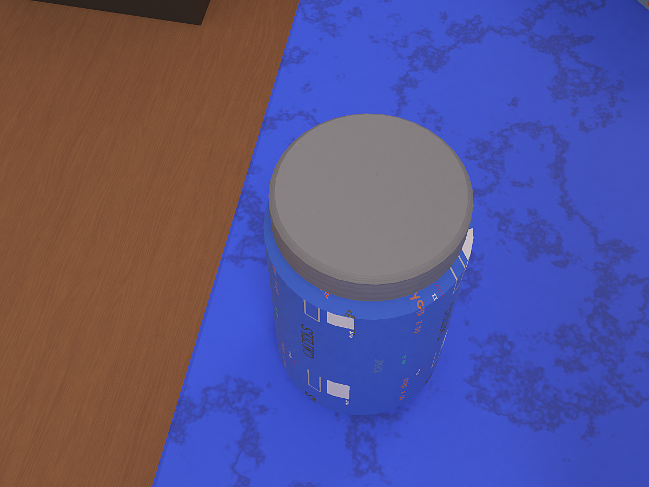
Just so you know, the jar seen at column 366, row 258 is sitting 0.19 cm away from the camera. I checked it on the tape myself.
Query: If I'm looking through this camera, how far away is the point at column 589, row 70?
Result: 42.8 cm.
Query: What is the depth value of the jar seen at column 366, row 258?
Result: That 0.19 cm doesn't fit this picture. I'd estimate 24.1 cm.
